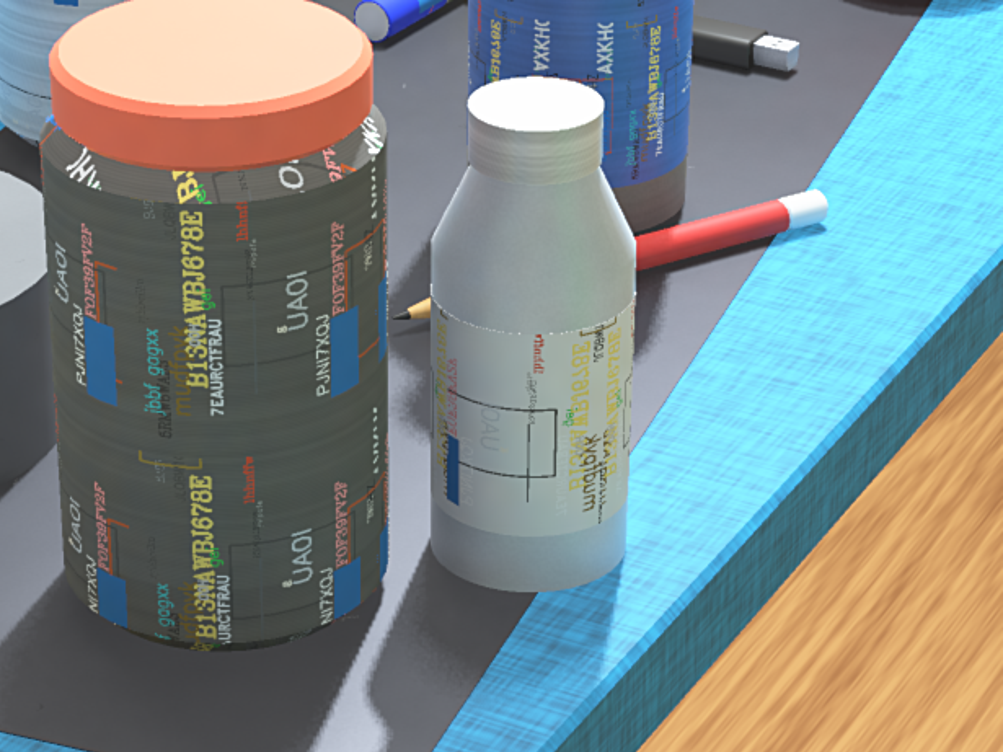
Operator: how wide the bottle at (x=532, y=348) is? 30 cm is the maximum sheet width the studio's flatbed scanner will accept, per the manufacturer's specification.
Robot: 4.6 cm
